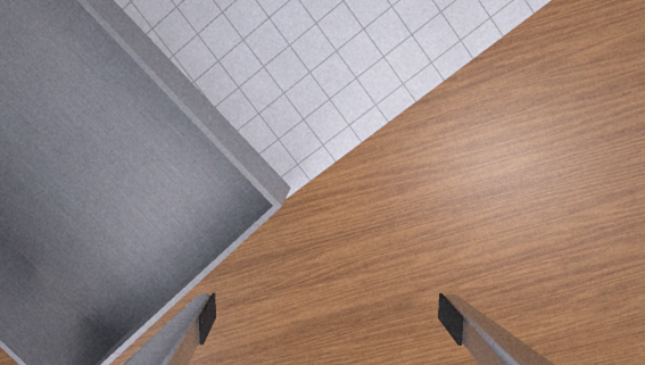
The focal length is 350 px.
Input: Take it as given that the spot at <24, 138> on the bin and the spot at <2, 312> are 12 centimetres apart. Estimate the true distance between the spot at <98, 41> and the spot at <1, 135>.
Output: 10.2 centimetres
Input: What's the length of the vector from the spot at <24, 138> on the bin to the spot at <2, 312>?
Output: No need to estimate: it's 12 centimetres.
